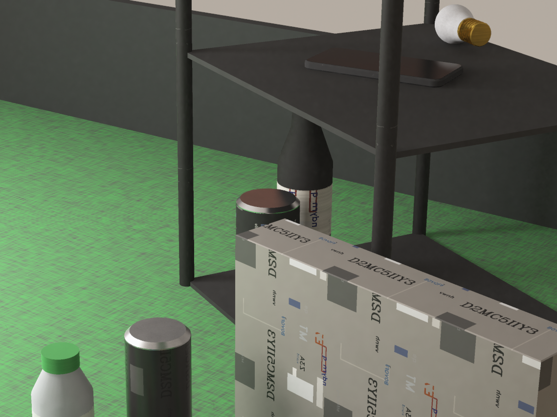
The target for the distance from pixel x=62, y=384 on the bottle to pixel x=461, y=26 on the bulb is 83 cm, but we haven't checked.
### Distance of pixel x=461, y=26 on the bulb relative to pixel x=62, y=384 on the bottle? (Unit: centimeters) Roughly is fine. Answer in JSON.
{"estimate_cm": 59}

